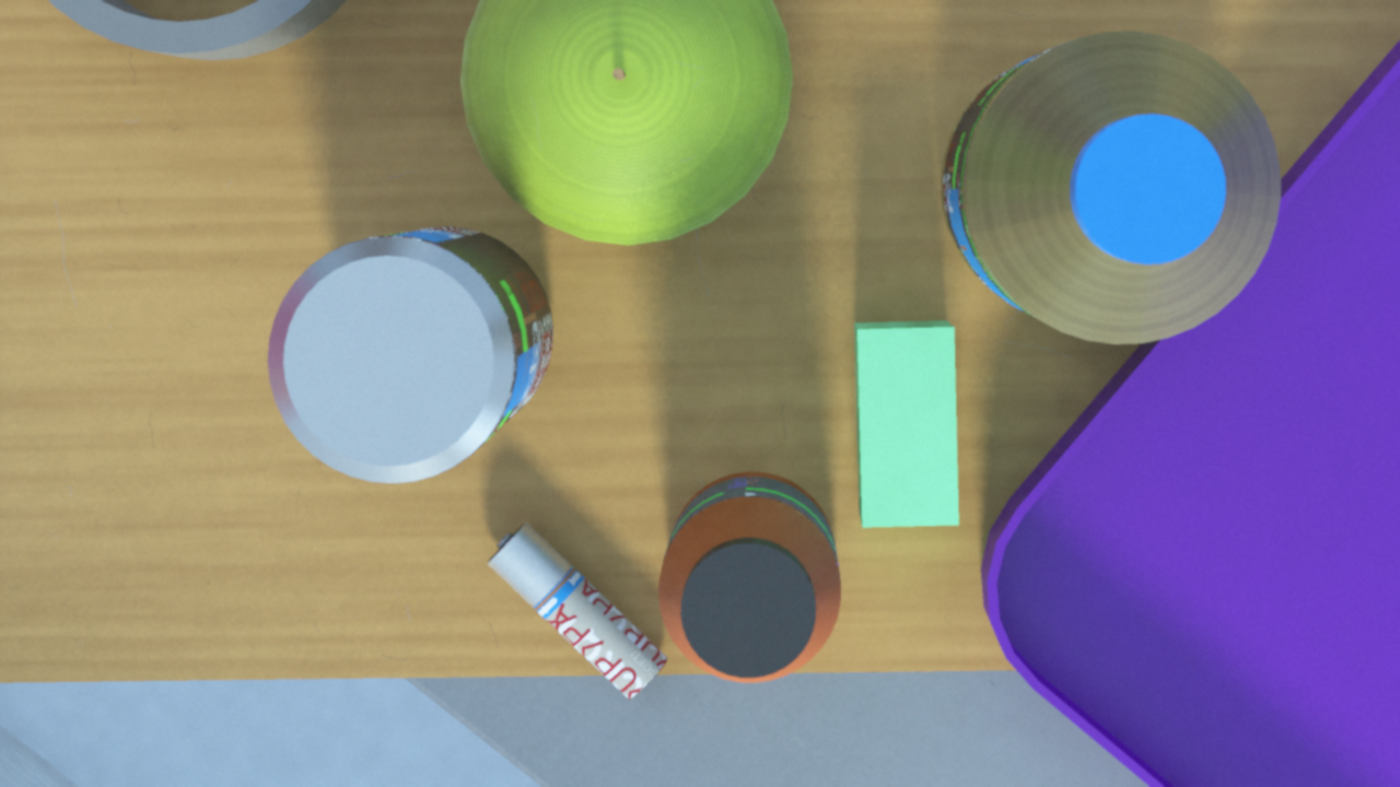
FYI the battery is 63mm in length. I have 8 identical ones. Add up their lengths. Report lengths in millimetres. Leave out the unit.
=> 504
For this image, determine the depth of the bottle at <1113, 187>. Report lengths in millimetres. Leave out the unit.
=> 830
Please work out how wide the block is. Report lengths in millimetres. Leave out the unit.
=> 29
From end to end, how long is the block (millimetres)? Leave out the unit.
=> 60
